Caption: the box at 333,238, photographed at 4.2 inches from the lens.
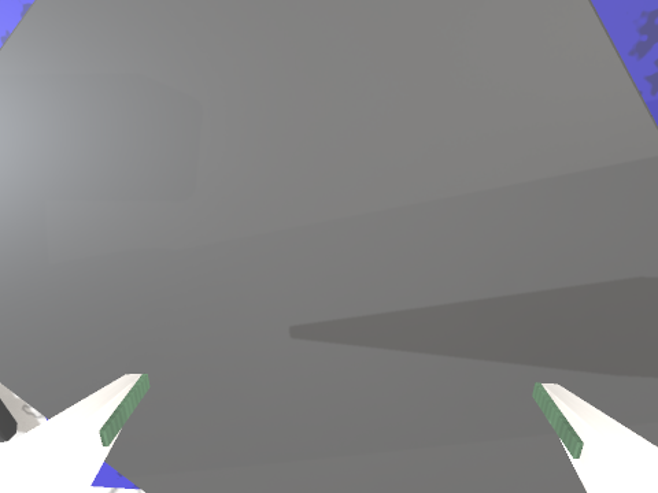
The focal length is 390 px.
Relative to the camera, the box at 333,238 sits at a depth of 4.2 inches.
